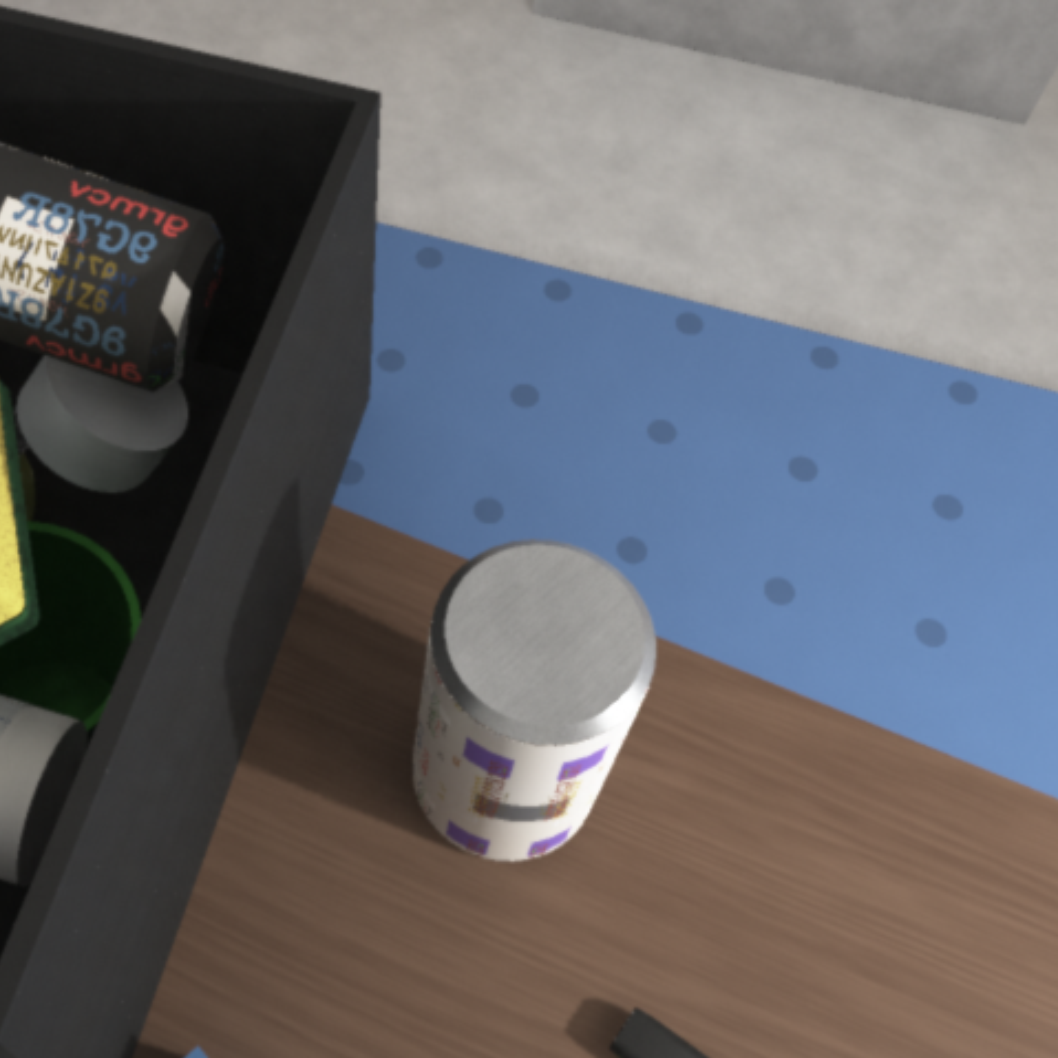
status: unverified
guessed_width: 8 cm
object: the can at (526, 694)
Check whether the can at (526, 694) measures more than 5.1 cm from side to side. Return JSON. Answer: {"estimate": true}
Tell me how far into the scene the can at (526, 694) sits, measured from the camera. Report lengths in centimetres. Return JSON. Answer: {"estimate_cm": 41.1}
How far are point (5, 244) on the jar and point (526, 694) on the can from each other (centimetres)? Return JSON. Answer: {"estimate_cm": 20.6}
